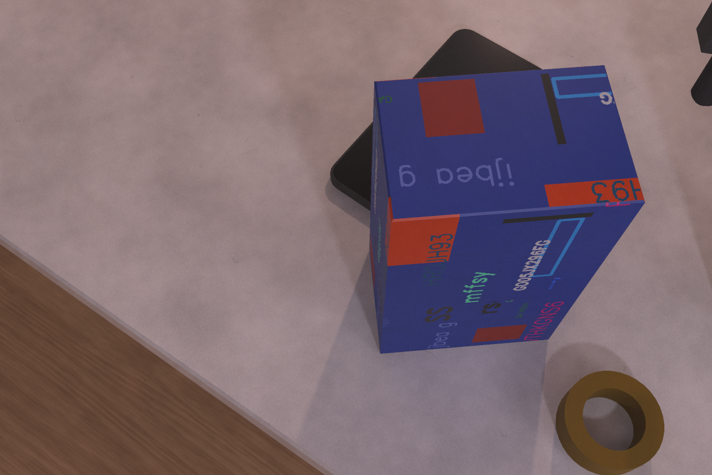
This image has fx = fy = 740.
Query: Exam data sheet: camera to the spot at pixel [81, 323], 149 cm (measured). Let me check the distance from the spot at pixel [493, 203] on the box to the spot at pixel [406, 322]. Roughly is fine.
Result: Straight line: 15 cm.
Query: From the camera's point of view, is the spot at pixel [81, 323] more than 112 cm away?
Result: Yes
